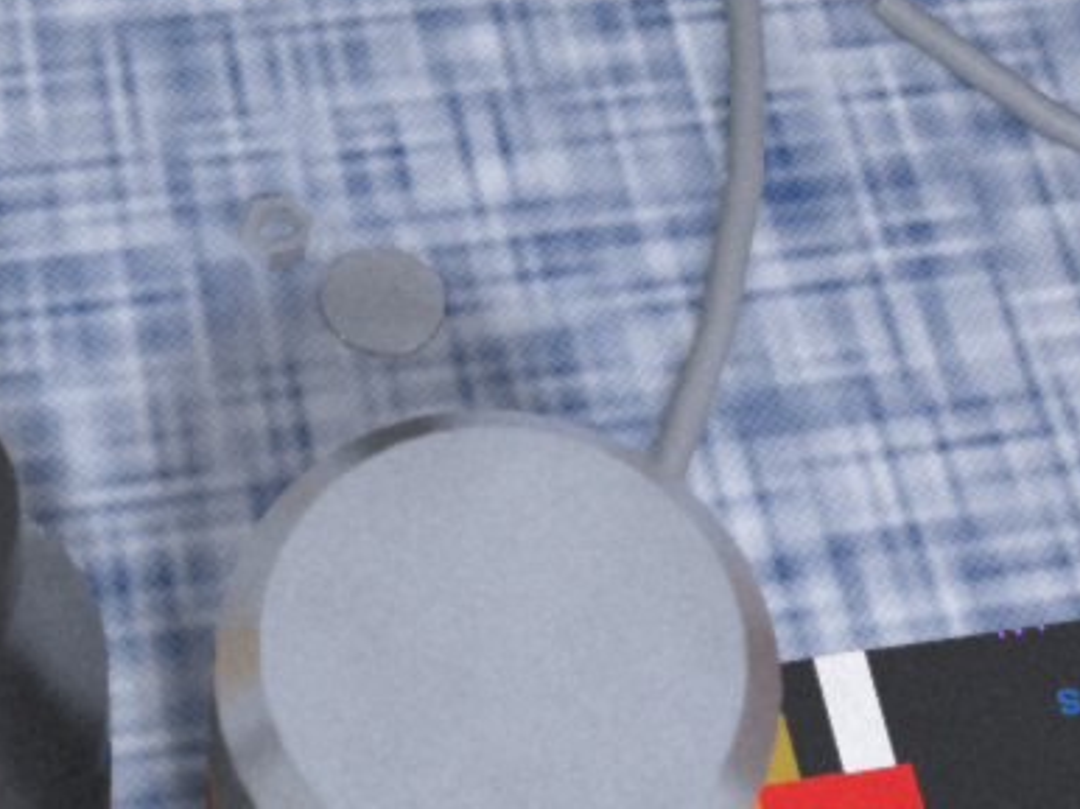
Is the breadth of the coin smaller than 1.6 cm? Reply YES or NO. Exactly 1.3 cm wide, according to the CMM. YES
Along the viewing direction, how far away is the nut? 32 cm
